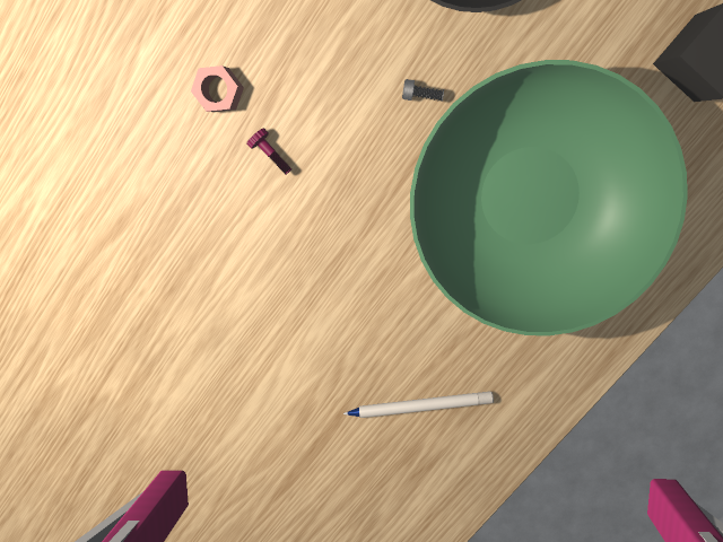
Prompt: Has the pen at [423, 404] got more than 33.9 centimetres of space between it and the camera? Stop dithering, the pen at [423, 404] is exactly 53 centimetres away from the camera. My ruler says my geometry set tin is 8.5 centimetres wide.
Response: yes

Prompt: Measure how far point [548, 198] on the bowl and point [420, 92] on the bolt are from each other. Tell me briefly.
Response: It comes to 14.4 centimetres.

